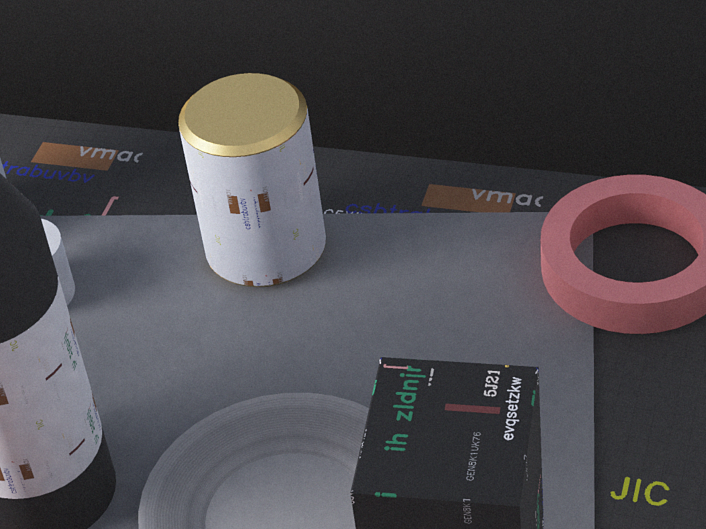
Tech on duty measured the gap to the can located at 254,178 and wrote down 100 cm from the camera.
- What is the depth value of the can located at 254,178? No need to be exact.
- You said it's 100 cm.
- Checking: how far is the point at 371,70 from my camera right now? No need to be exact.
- 145 cm.
